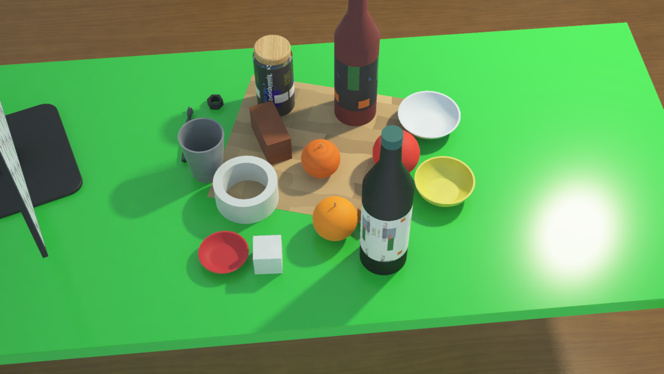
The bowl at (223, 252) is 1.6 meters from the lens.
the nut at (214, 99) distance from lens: 1.82 meters
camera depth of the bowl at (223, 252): 1.6 meters
